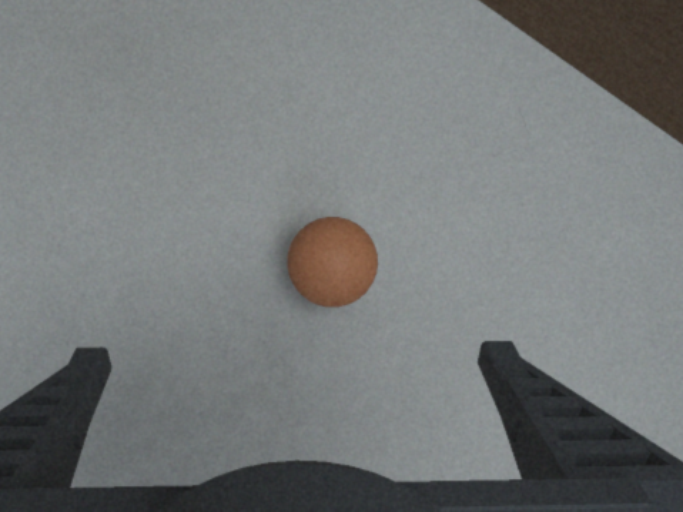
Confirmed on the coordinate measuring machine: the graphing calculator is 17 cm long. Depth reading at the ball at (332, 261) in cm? That's 21.9 cm.
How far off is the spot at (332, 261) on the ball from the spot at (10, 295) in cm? About 13.4 cm, straight-line.
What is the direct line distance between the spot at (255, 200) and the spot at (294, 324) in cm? Just about 6.1 cm.
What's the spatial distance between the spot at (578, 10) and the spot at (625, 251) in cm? It's about 124.5 cm.
